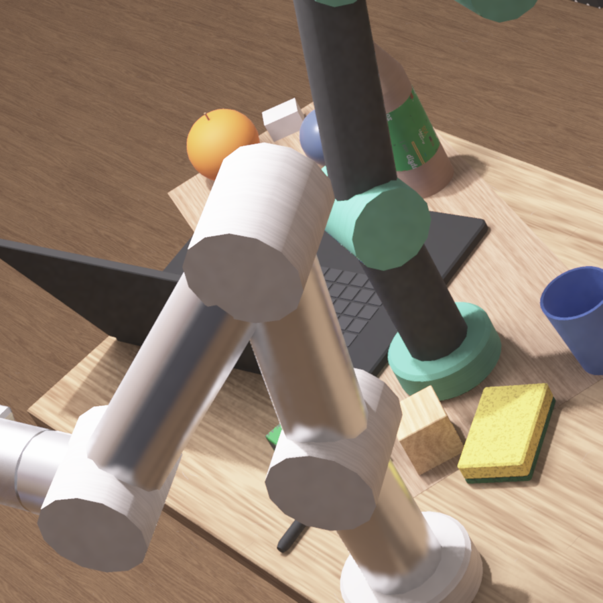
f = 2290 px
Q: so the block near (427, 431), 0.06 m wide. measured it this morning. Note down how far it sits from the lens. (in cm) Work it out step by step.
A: Physical span ≈ 6.0 cm (your figure)
Endpoints: (401, 443), (448, 418)
Span in pixels = √((448 − 401)² + (443 − 418)²) = 53 px
Depth = focal length × physical span / span in pixels = 2290 × 6.0 / 53 = 259.2 cm
